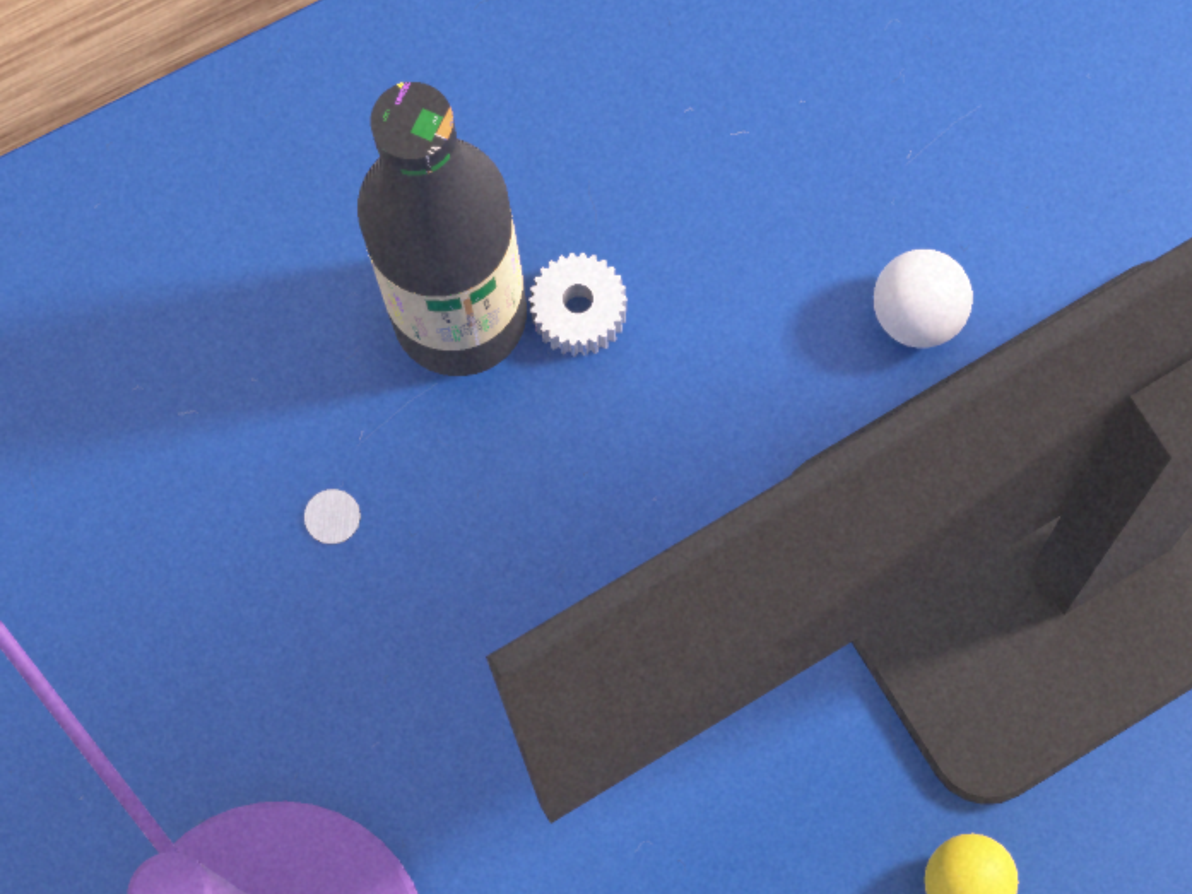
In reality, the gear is 0.04 m wide.
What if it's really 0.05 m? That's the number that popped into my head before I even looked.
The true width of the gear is 0.04 m.
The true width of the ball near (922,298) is 0.04 m.
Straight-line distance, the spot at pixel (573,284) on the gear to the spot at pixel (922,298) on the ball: 0.15 m.
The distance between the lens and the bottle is 1.08 m.
